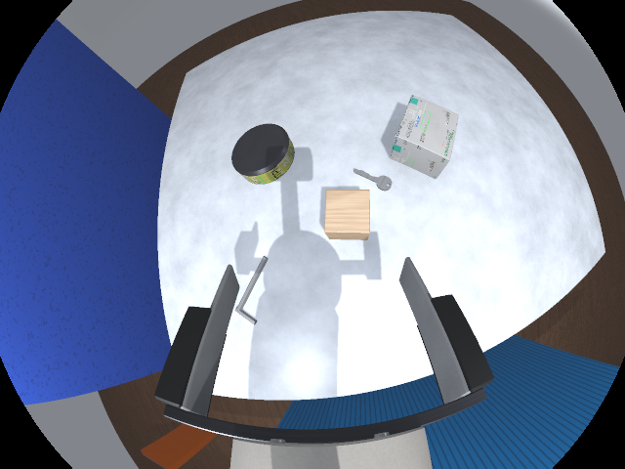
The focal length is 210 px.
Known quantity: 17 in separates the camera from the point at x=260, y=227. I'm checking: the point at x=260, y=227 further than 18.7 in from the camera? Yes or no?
No.
